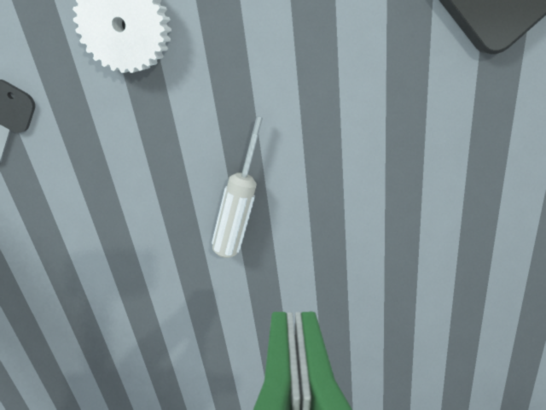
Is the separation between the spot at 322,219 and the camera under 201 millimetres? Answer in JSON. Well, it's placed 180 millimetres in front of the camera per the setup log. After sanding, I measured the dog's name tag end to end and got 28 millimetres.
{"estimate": true}
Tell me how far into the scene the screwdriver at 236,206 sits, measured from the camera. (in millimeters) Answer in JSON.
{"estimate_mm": 164}
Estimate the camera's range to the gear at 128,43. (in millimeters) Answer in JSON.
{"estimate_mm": 141}
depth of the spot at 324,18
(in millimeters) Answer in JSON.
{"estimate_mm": 143}
